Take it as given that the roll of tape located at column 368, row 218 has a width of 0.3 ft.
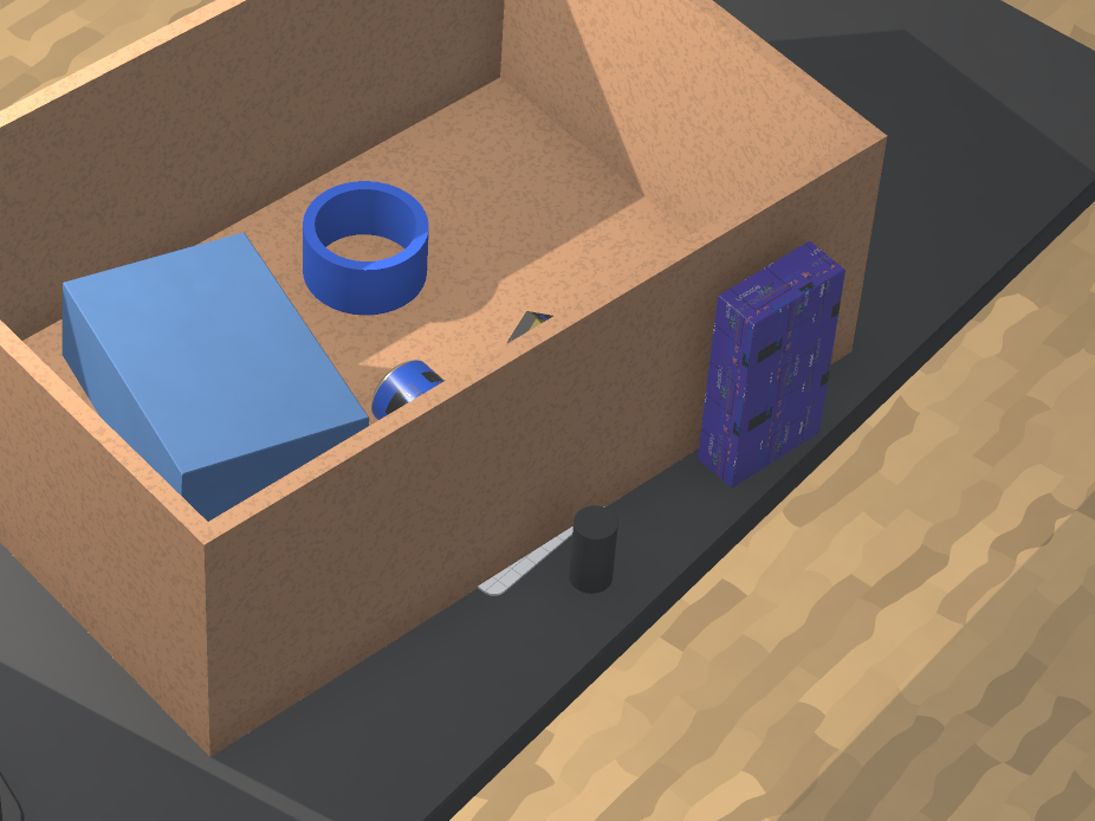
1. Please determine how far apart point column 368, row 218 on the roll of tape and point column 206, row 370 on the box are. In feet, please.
about 1 ft
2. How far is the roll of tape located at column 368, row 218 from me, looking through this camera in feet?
about 9.1 ft
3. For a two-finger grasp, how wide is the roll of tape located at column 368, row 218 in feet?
0.3 ft
